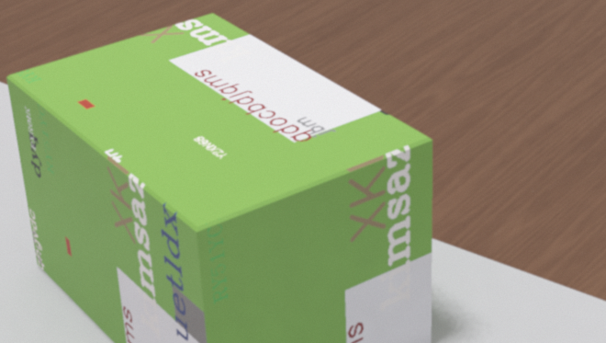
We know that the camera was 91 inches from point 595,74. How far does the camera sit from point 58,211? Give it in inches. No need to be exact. 14 inches.
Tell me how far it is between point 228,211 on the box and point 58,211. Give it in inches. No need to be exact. 3 inches.
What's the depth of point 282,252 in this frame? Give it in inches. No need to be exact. 12 inches.
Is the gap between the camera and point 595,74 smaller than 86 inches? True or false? False.
